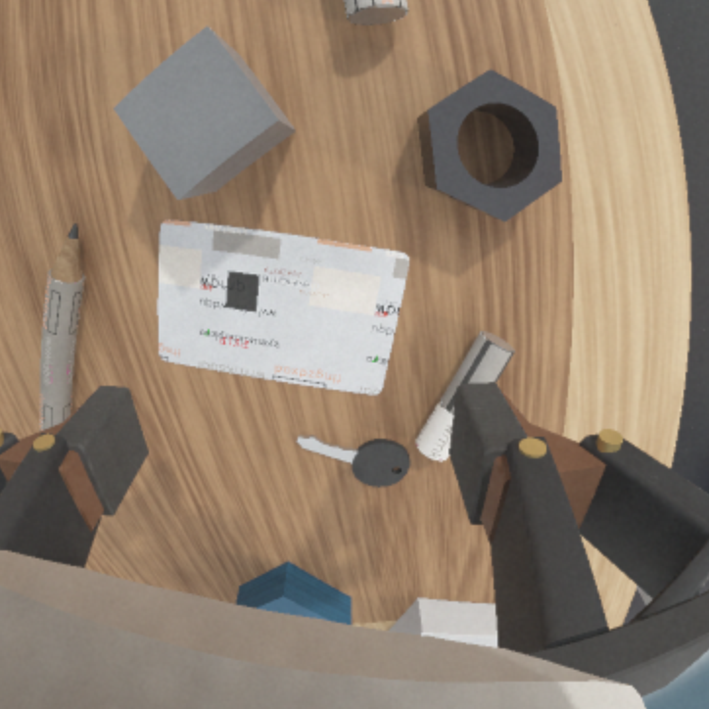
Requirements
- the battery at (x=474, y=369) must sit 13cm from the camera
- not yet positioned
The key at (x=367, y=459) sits 16.8cm from the camera.
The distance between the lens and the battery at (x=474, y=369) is 14.1cm.
